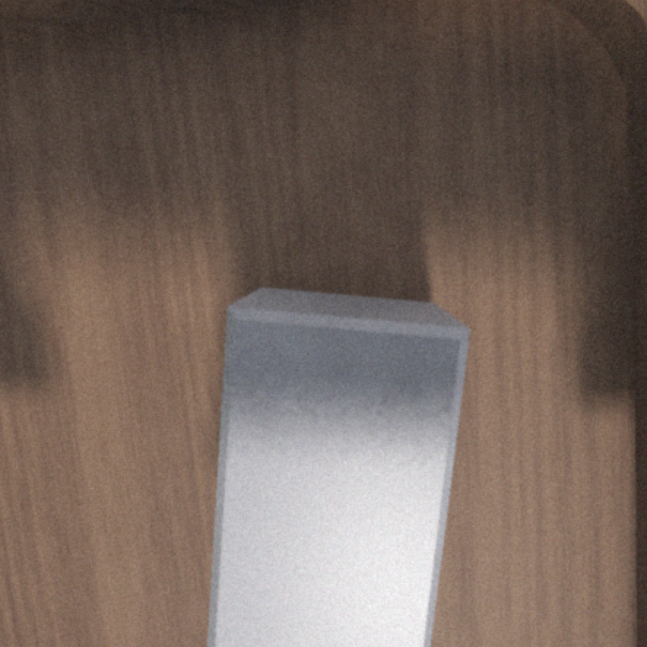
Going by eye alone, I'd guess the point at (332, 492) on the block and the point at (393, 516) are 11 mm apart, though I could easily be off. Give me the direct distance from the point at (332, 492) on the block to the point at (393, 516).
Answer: About 9 mm.
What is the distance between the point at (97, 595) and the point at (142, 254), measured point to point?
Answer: About 74 mm.
